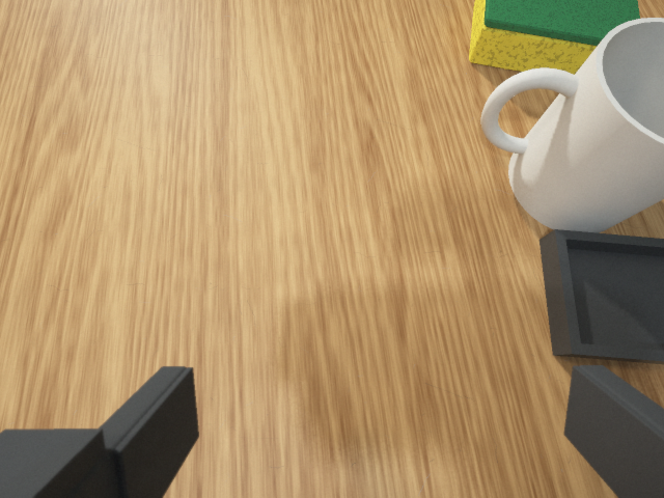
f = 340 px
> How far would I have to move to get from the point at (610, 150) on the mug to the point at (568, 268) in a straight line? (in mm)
around 69 mm
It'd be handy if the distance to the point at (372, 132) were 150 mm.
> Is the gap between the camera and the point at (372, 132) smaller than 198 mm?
no
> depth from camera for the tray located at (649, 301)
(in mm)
around 200 mm
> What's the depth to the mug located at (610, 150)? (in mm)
around 157 mm
